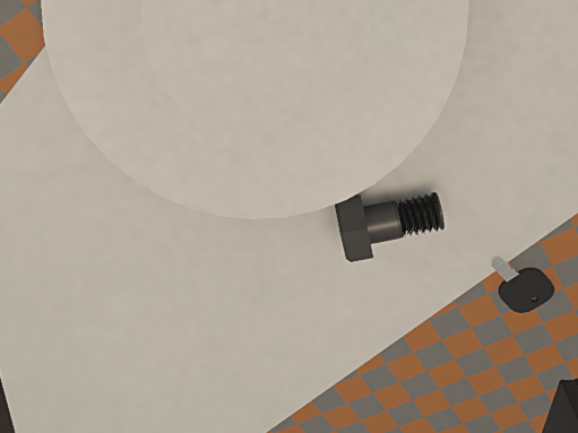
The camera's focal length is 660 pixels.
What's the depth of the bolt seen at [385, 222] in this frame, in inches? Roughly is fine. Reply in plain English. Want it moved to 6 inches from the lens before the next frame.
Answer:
Roughly 13 inches from the viewpoint.
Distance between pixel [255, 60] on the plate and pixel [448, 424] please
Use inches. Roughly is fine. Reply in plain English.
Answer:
Around 11 inches.
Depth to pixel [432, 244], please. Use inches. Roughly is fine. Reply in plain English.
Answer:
That's 14 inches.
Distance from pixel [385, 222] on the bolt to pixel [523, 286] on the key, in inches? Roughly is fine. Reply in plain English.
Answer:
Straight line: 4 inches.
